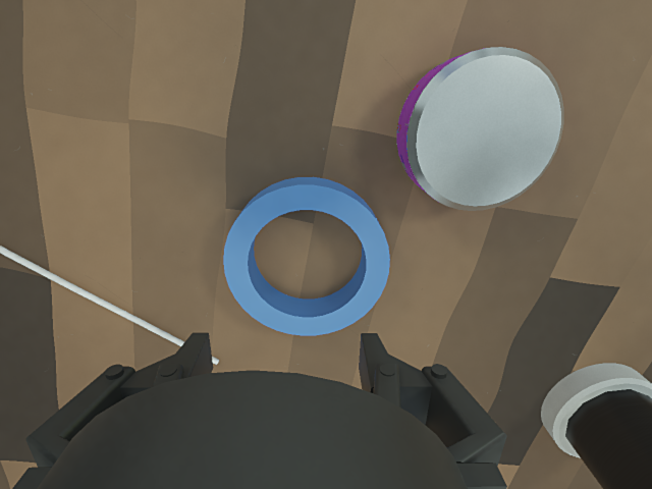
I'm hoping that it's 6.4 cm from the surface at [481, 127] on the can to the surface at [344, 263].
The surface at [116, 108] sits 21.2 cm from the camera.
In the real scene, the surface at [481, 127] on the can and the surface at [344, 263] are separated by 12.1 cm, point to point.
